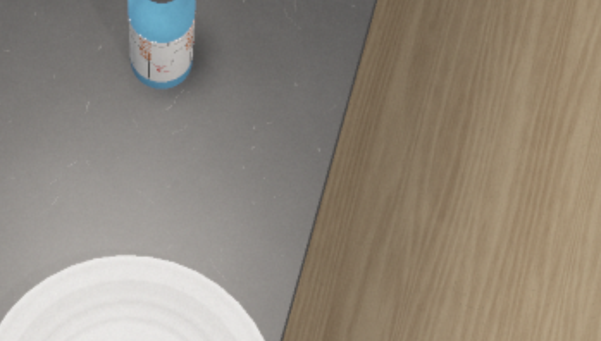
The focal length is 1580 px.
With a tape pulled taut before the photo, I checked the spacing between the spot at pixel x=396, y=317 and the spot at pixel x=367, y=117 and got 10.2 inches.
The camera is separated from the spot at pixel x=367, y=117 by 79.4 inches.
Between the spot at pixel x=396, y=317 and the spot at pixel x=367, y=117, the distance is 10.2 inches.
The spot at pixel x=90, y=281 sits 45.5 inches from the camera.
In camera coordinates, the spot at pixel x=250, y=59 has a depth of 48.9 inches.
